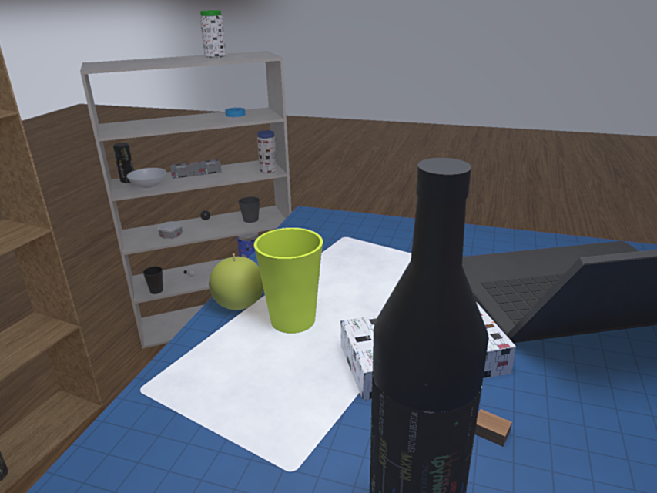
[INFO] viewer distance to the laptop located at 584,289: 522 mm
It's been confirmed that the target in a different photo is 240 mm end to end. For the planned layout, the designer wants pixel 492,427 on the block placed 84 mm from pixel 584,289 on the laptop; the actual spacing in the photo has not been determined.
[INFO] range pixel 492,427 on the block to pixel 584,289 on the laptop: 165 mm
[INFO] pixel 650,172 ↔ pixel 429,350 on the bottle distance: 4025 mm
